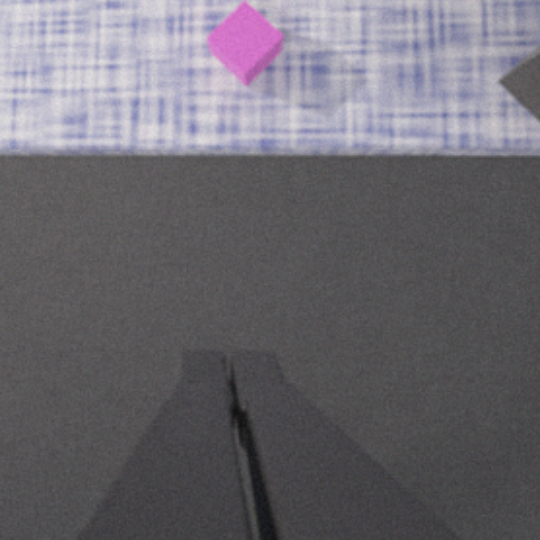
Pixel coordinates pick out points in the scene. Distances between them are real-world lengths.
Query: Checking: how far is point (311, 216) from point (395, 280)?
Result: 16.8 cm
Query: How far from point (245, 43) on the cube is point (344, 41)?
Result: 6.5 cm
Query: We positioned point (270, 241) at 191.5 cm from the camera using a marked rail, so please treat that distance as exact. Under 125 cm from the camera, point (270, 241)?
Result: No
